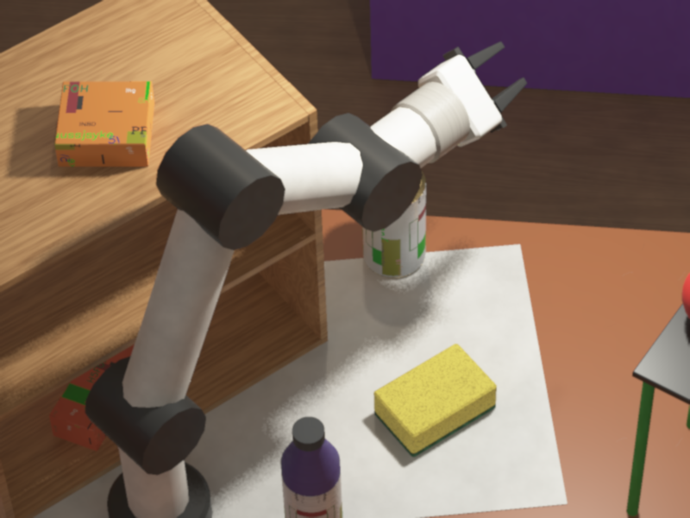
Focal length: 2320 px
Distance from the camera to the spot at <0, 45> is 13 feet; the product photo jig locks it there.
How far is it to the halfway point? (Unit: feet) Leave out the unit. 6.5
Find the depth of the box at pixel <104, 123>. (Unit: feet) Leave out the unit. 7.1
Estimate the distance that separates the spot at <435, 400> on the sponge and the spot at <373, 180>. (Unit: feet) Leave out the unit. 1.1
